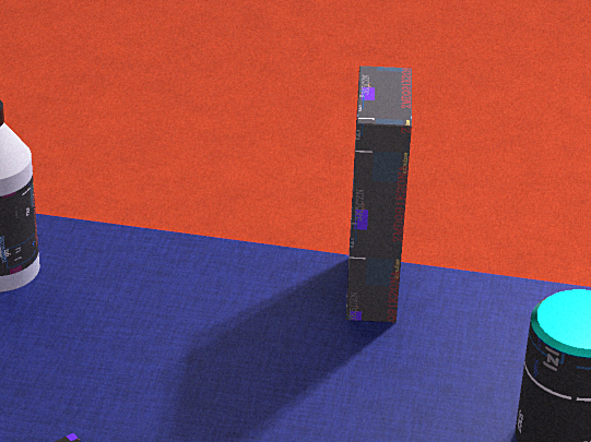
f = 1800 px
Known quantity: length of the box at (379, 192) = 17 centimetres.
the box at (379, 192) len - 17 centimetres
